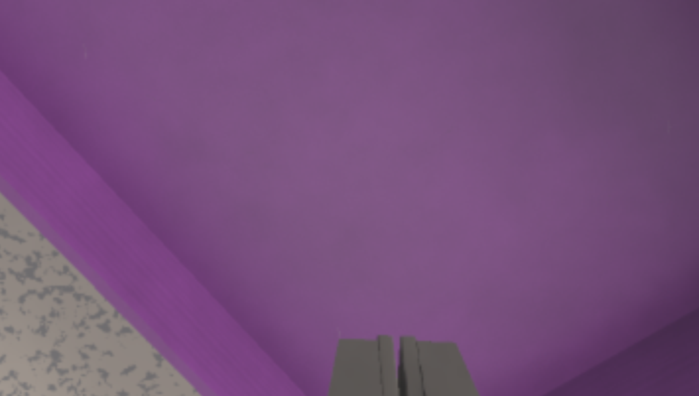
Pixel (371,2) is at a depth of 249 mm.
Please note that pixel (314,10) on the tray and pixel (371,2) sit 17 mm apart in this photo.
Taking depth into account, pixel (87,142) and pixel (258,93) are 57 mm apart.
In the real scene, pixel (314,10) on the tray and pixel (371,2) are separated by 17 mm, point to point.
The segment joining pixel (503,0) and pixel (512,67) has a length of 21 mm.
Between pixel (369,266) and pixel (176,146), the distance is 75 mm.
